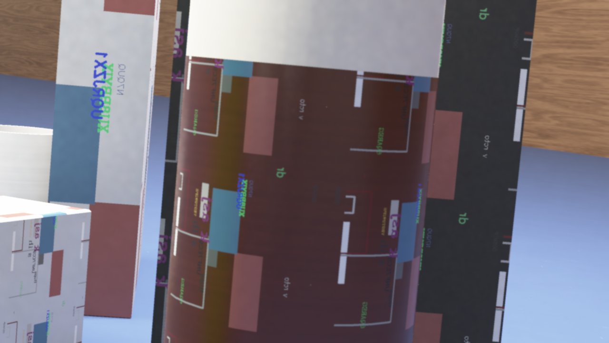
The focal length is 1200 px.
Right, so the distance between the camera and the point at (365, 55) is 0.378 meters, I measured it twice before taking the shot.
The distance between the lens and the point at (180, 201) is 0.407 meters.
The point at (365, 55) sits 0.378 meters from the camera.
